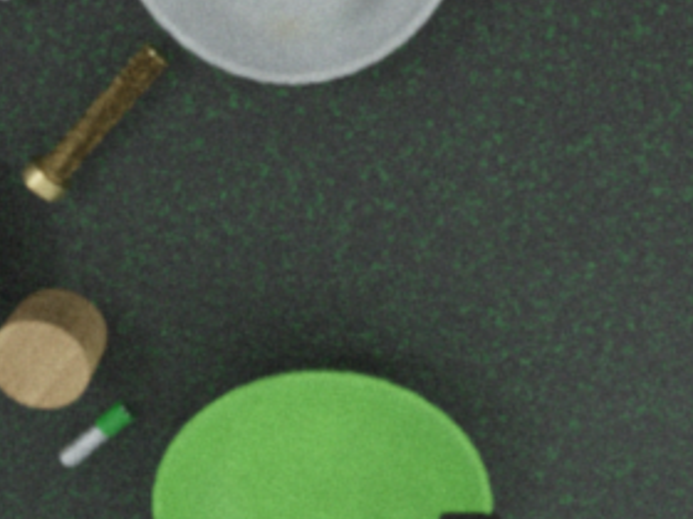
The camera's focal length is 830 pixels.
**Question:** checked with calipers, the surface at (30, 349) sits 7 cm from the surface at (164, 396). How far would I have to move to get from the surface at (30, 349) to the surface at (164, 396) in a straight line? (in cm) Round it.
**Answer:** I get 7 cm.

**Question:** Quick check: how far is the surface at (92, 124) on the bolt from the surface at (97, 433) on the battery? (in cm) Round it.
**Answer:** I get 15 cm.

